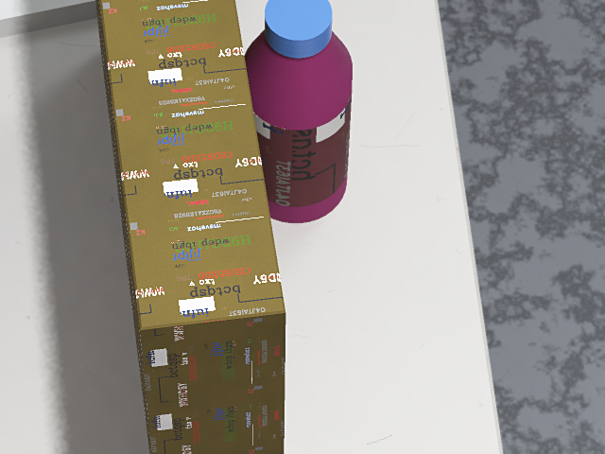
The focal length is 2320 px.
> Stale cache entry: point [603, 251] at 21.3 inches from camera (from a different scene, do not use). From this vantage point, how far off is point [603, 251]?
Relative to the camera, point [603, 251] sits at a depth of 80.8 inches.
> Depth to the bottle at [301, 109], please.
The depth at the bottle at [301, 109] is 41 inches.
